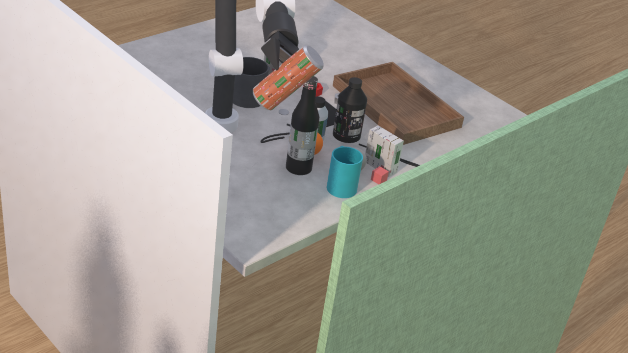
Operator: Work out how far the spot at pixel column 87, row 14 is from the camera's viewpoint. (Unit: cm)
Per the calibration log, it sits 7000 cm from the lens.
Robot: It looks closer to 409 cm, so I'd double-check that 7000 cm.
